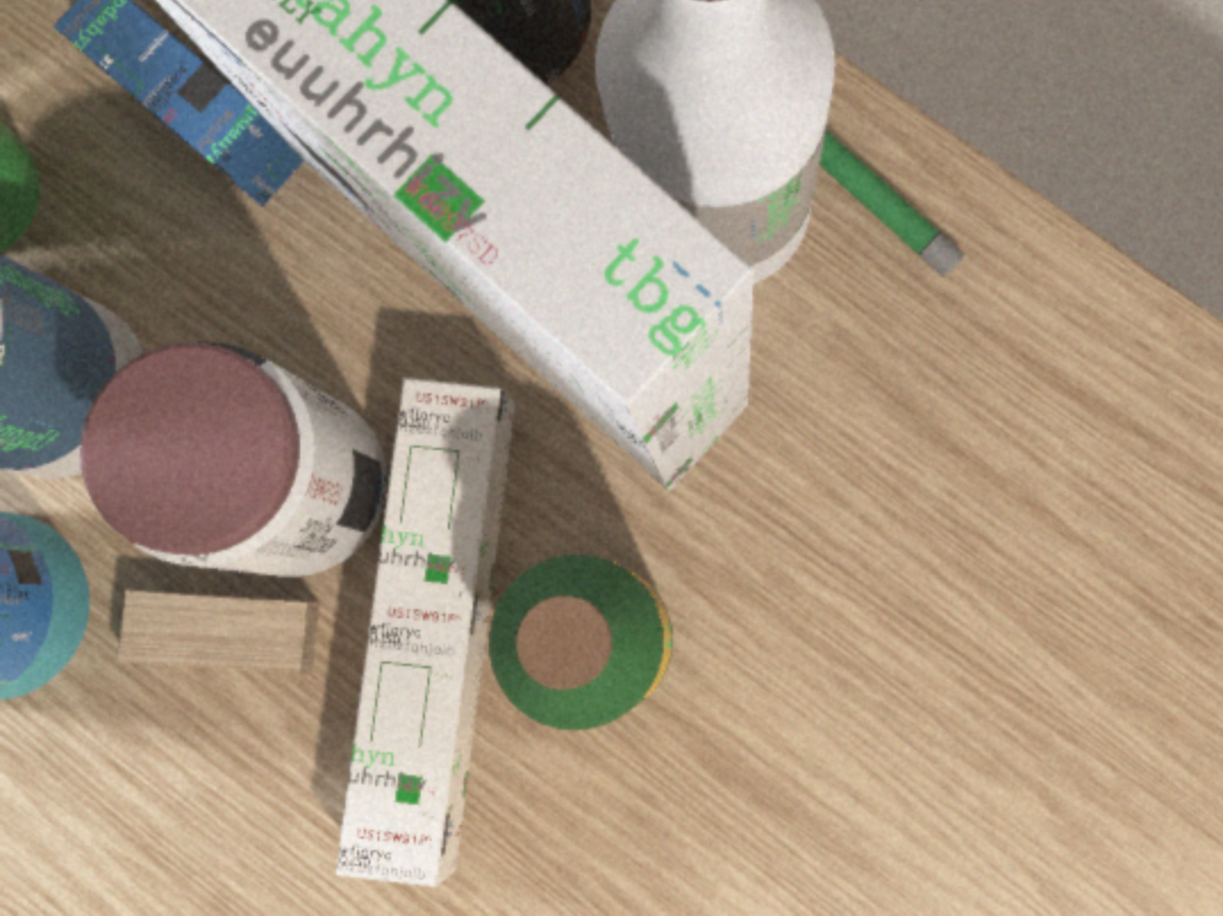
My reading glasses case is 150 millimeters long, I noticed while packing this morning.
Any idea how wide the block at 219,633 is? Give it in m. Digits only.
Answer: 0.027
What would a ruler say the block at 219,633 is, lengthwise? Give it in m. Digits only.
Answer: 0.077
